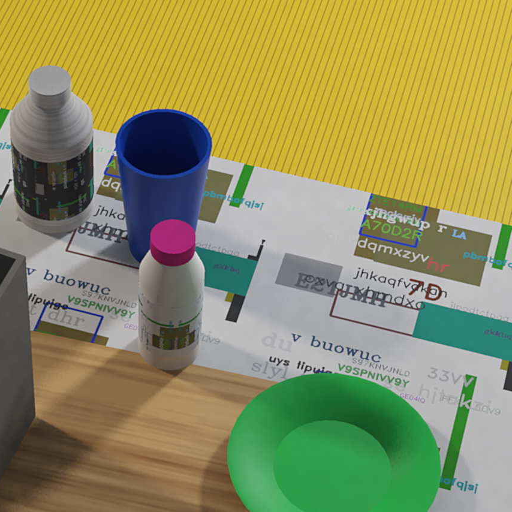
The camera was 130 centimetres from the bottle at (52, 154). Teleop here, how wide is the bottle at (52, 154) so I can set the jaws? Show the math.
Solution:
Depth ~ 130.0 cm (from the question)
Edges: (11, 150), (93, 148)
Span in pixels = sqrt((93 - 11)**2 + (150 - 148)**2) = 82 px
Focal length ~ 1770 px
Actual span = depth * span in pixels / focal length = 130.0 * 82 / 1770 = 6.0 cm
